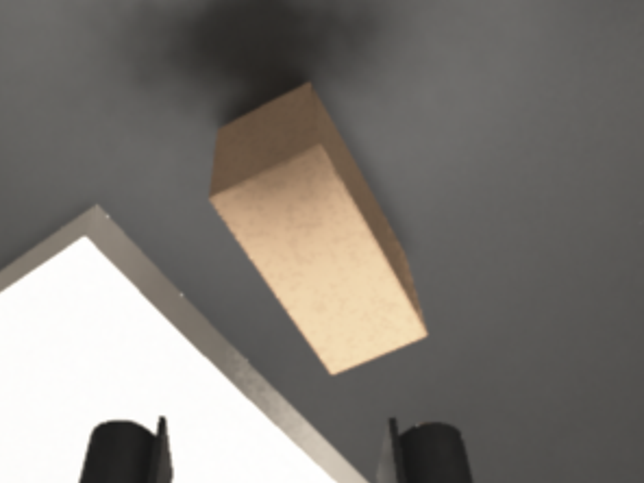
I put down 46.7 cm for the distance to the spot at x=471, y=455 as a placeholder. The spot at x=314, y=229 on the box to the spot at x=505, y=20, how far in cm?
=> The distance is about 9.6 cm.
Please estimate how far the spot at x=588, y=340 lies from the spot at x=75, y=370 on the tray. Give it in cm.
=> Around 23 cm.
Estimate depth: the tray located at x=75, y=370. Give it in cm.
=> Approximately 29.4 cm.
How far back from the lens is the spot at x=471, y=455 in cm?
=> I'd say 34.8 cm.
